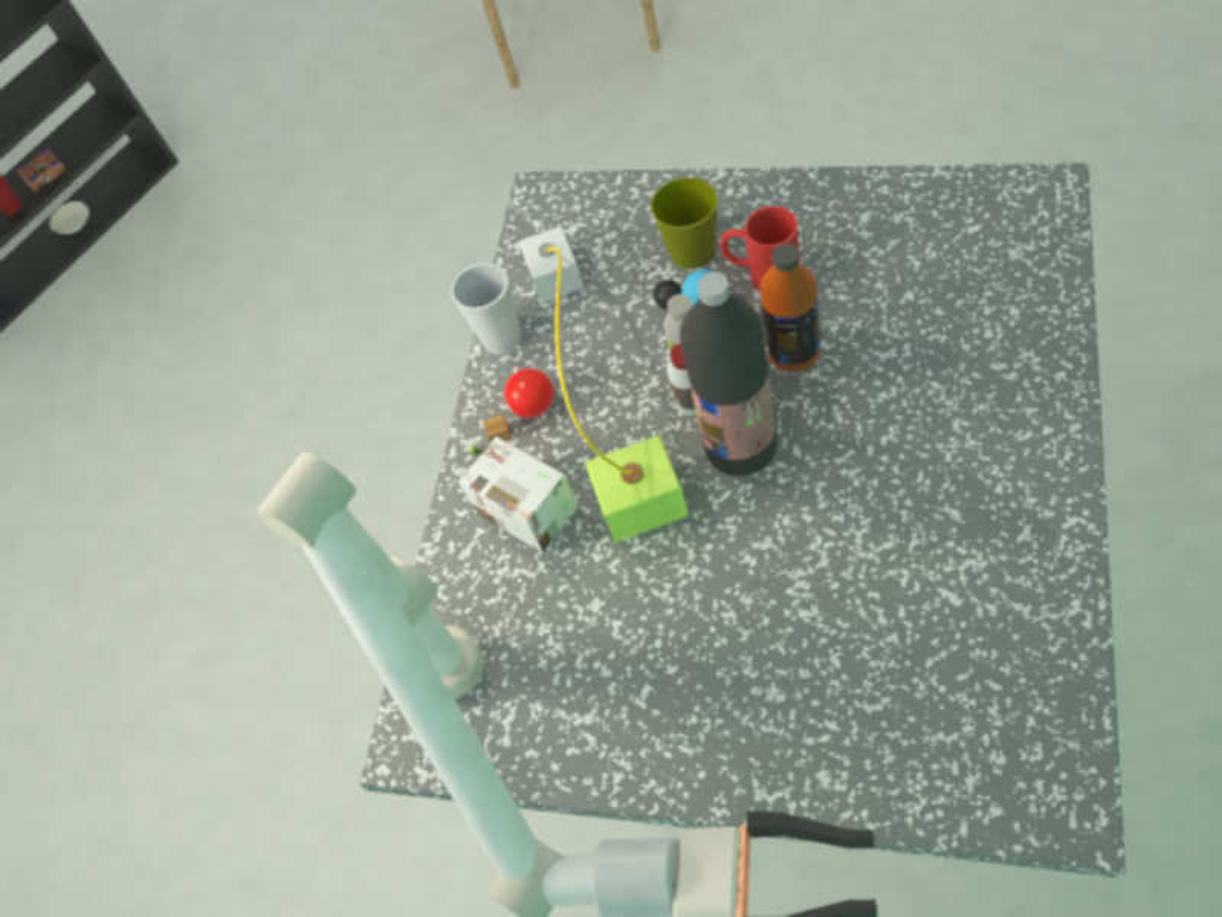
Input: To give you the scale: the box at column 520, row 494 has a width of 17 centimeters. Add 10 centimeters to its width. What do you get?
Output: 27 centimeters.
